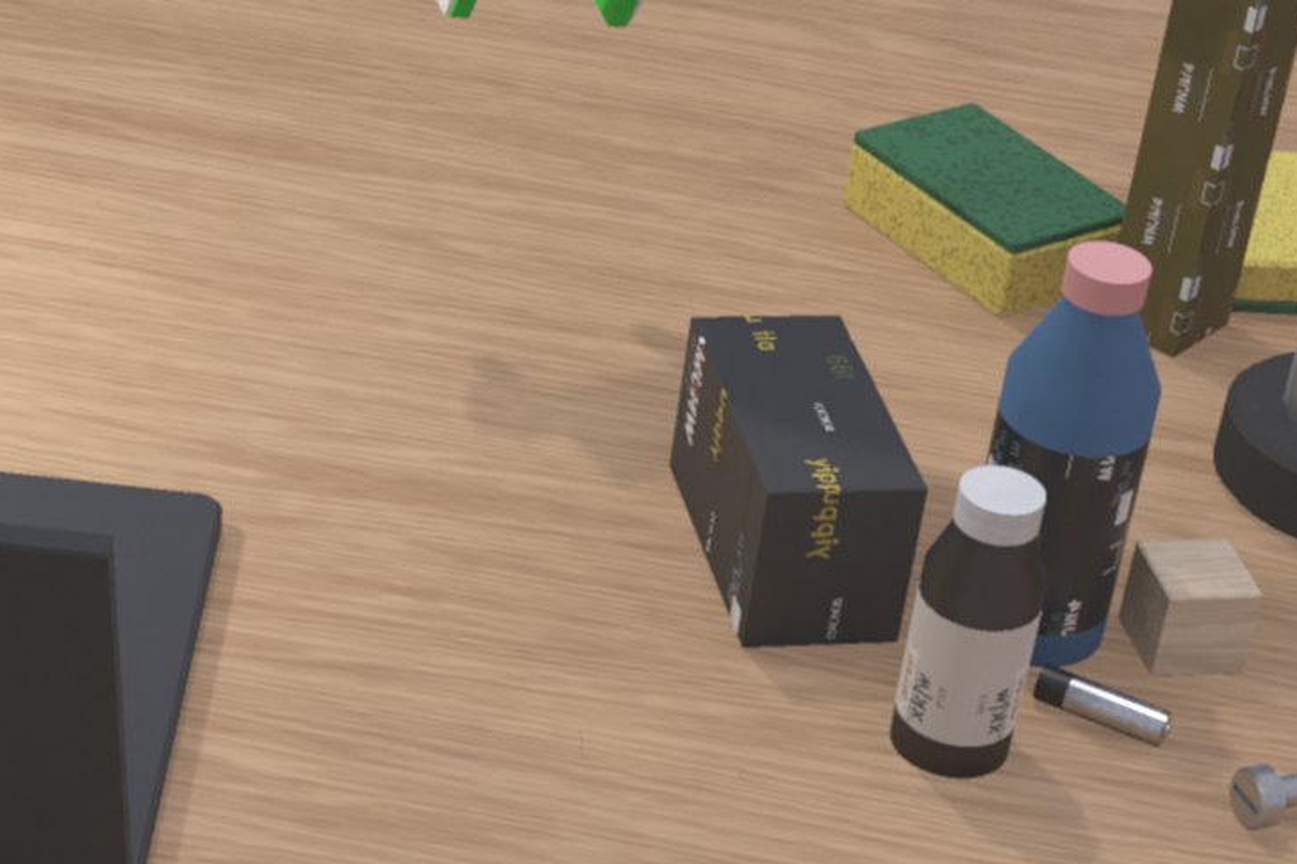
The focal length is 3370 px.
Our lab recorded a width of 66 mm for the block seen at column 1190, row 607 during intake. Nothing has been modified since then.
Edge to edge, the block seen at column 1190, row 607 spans 66 mm.
